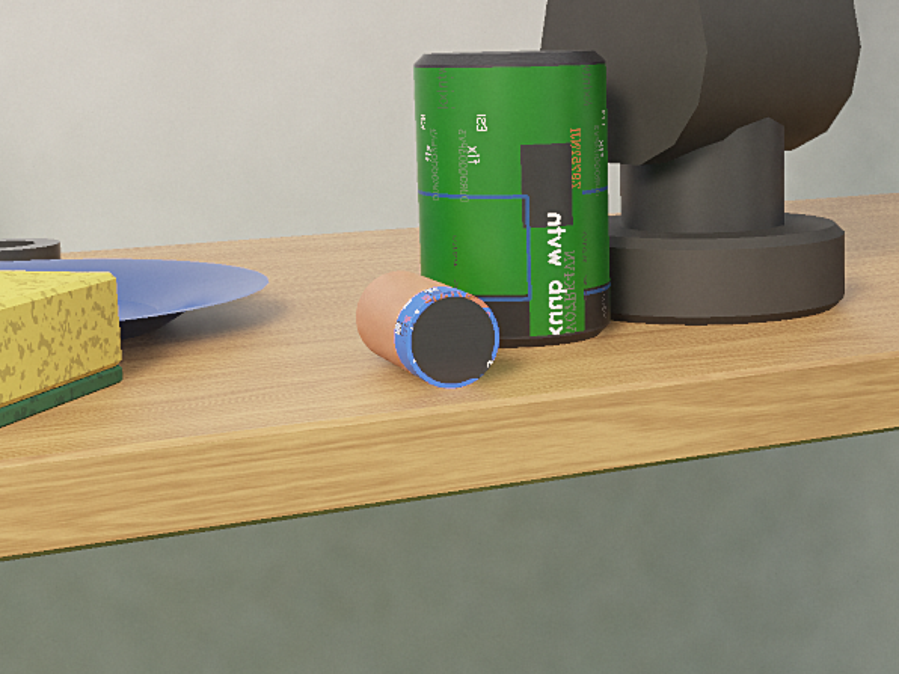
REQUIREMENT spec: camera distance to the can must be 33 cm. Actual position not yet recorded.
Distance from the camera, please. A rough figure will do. about 67 cm
